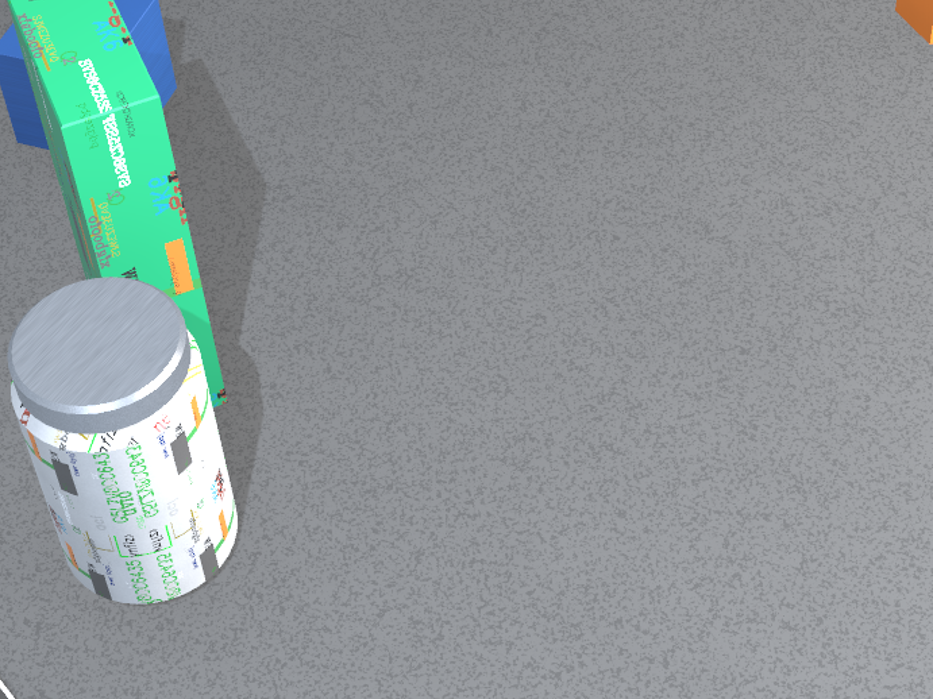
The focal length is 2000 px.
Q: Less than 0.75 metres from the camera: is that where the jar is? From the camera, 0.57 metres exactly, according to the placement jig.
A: Yes.
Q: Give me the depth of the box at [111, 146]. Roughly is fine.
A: The camera is 0.59 metres from the box at [111, 146].
